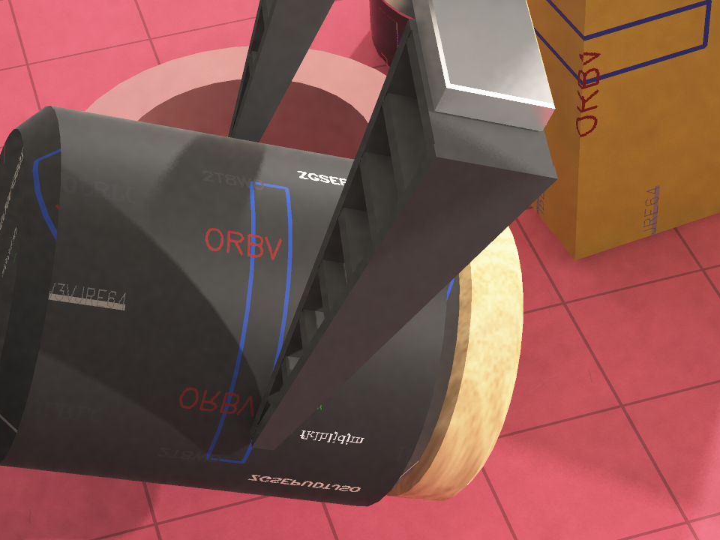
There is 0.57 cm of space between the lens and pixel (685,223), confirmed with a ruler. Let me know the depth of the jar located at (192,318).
about 36.7 cm
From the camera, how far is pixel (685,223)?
That 0.57 cm doesn't fit this picture. I'd estimate 56.9 cm.
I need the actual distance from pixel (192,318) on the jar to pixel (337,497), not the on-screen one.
about 6.1 cm
